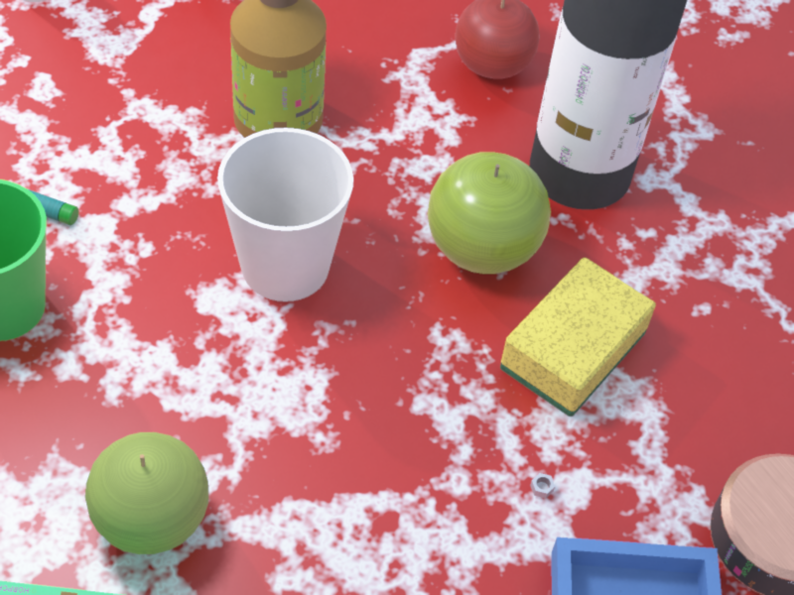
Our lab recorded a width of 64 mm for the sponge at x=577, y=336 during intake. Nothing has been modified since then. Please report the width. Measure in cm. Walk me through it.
Real size = 6.4 cm (your figure)
There's nothing to calculate: the width is 6.4 cm.
